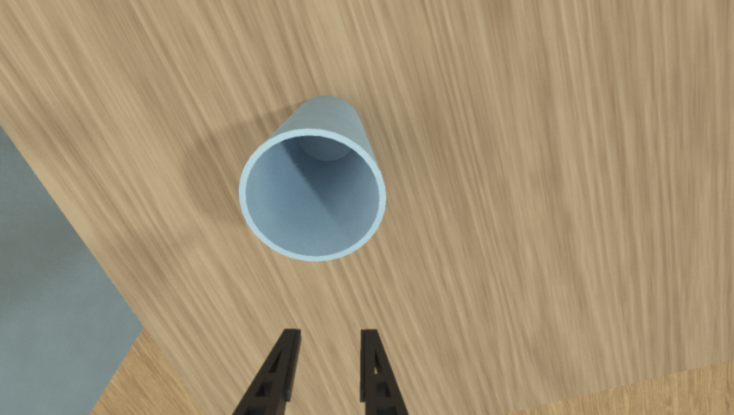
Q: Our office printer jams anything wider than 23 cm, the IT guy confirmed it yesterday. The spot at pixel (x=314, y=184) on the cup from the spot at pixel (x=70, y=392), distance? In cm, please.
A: 60.1 centimetres or so.
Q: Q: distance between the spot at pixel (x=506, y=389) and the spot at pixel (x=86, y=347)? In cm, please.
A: Straight line: 62.8 centimetres.
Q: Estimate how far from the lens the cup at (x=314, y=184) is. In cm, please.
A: Roughly 29 centimetres from the viewpoint.
